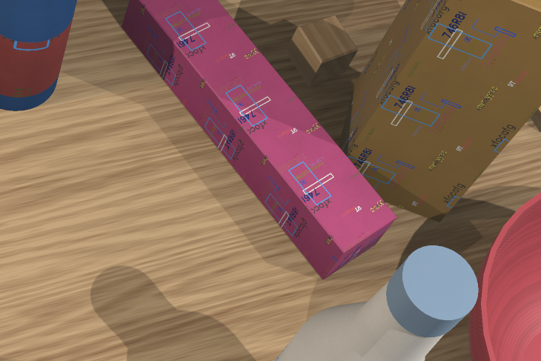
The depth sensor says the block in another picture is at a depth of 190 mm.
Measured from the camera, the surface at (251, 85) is 724 mm away.
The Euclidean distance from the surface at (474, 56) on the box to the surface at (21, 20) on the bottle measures 231 mm.
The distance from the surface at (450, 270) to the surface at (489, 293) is 247 mm.
